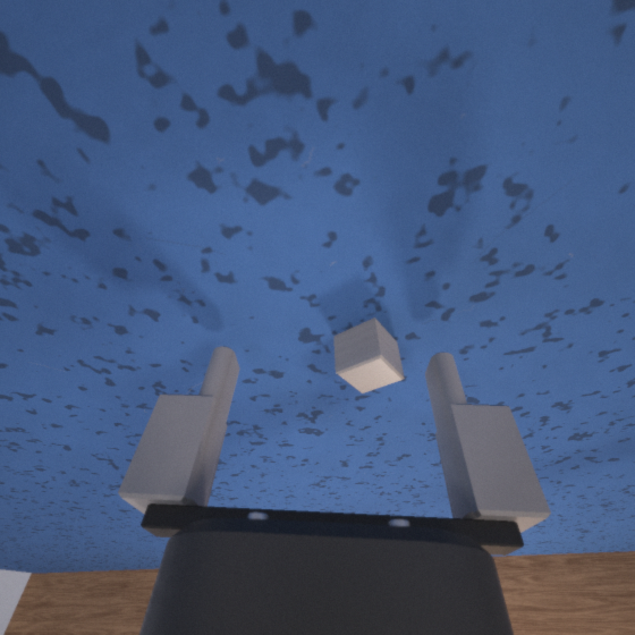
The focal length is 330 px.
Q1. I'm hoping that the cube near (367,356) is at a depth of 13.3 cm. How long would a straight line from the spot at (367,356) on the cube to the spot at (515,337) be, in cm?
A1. 7.1 cm

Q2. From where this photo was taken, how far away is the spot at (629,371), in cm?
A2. 16.7 cm

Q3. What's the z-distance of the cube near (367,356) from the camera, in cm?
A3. 12.6 cm

